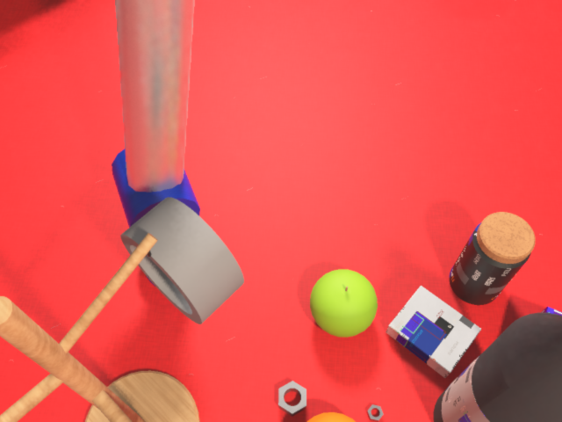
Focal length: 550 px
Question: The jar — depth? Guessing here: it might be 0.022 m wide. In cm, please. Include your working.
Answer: Physical span: about 6.4 cm
Opposite edges: (469, 240), (513, 277)
Apparent span = sqrt((513 - 469)^2 + (277 - 240)^2) = 57 px
Distance from the camera = focal length * physical span / apparent span = 550 * 6.4 / 57 = 61.8 cm
